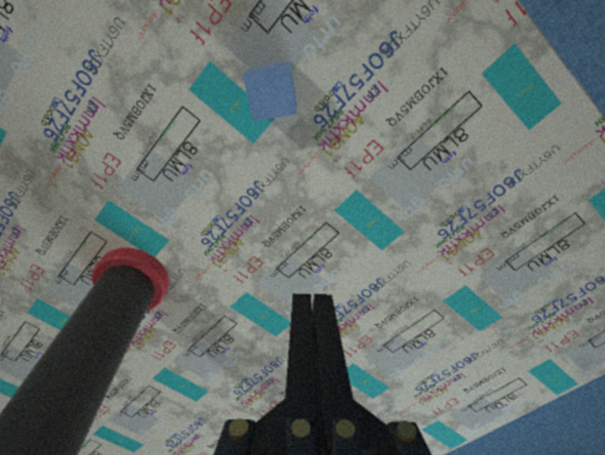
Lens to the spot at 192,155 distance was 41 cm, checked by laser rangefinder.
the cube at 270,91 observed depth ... 34 cm.
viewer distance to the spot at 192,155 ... 41 cm.
